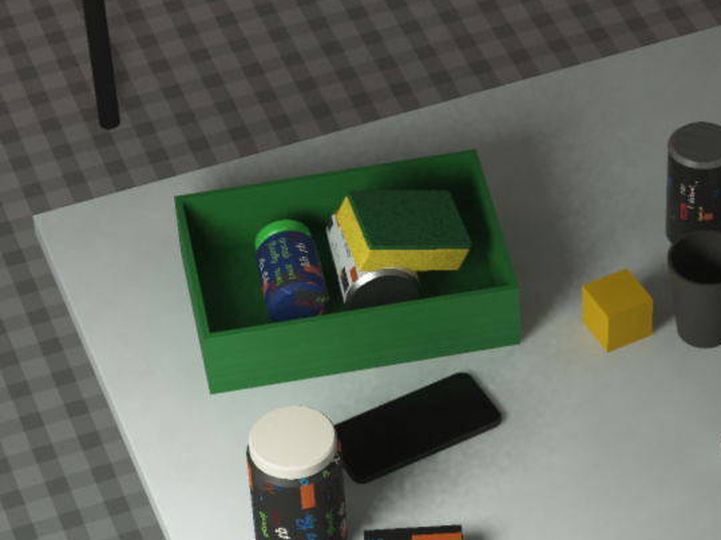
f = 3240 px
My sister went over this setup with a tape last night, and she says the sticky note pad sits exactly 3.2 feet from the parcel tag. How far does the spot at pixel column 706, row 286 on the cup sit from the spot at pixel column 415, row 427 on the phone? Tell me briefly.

That's roughly 1 foot.

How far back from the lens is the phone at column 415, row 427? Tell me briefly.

It's about 9.9 feet away.

